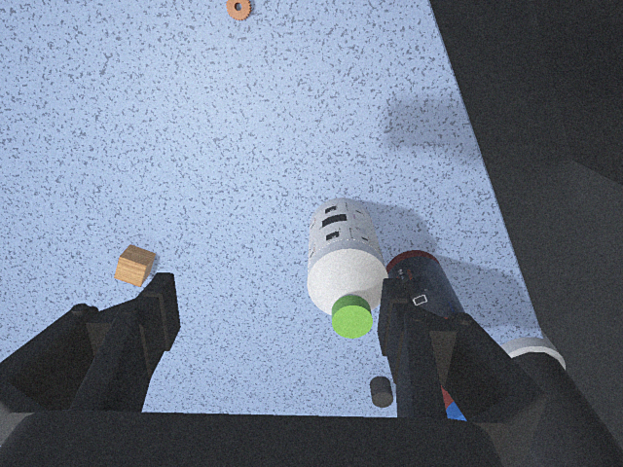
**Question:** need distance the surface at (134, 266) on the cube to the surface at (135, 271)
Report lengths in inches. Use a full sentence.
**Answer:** In the real scene, the surface at (134, 266) on the cube and the surface at (135, 271) are separated by 0.3 inches, point to point.

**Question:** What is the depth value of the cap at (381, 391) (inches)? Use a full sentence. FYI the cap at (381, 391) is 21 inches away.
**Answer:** The cap at (381, 391) has a depth from the camera of 21 inches.

